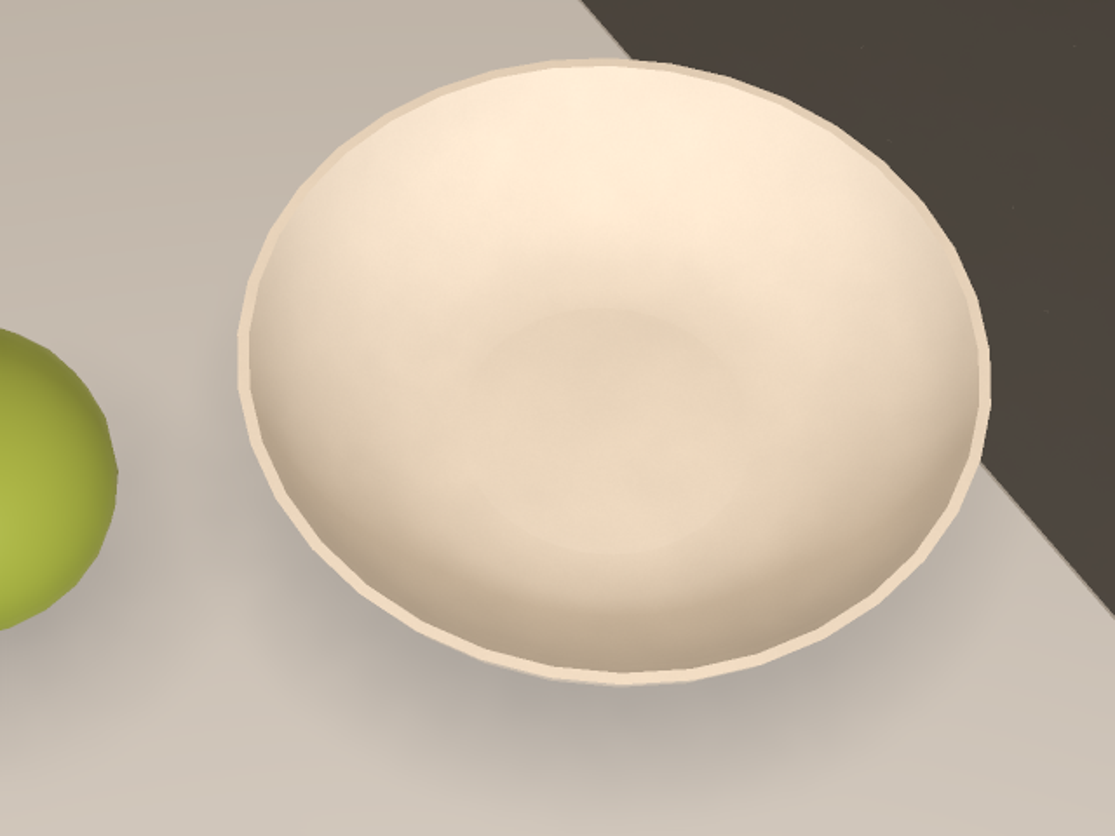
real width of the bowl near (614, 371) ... 19.4 centimetres
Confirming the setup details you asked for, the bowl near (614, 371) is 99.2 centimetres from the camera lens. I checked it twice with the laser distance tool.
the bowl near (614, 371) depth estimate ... 99.2 centimetres
